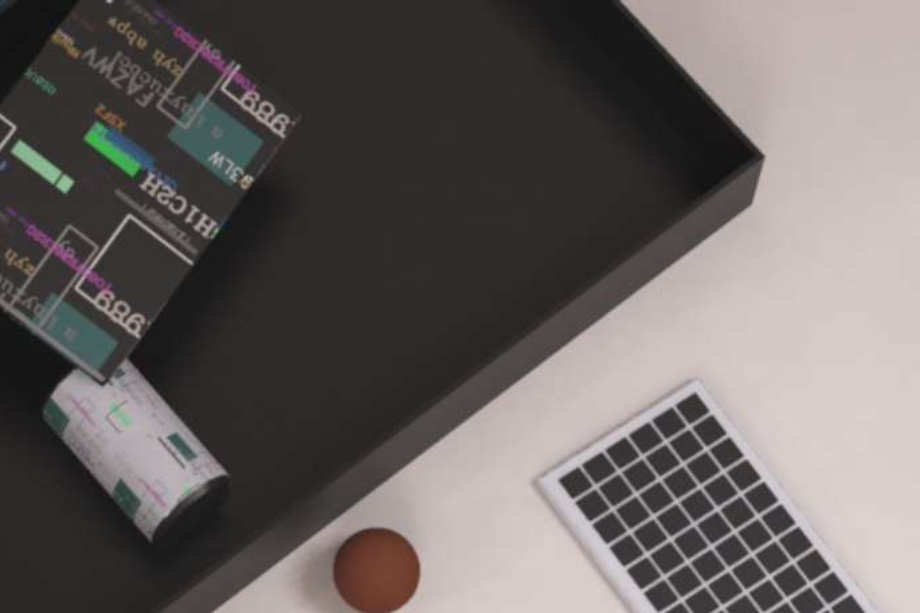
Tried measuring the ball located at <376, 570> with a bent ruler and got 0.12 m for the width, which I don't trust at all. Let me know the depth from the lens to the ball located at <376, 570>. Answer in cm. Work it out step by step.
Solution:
Actual size ≈ 5.5 cm
Edges: (346, 540), (406, 601)
Size in the image = √((406 - 346)² + (601 - 540)²) = 86 px
Focal length ≈ 5270 px
Distance = focal length × actual size / size in the image = 5270 × 5.5 / 86 = 337.0 cm
